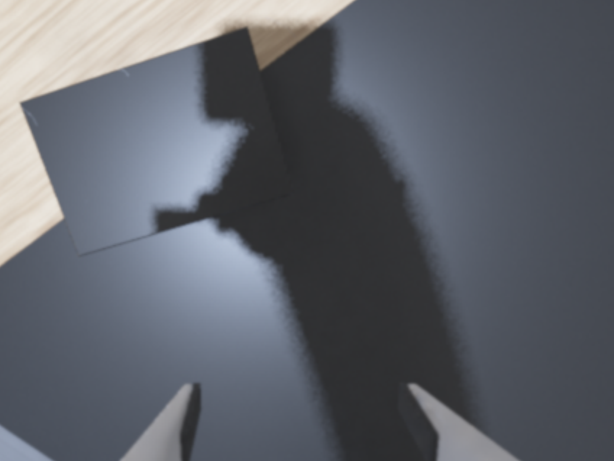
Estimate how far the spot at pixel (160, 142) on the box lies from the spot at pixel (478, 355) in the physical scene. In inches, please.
9.6 in
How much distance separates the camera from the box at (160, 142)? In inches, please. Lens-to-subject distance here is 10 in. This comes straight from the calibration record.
10 in
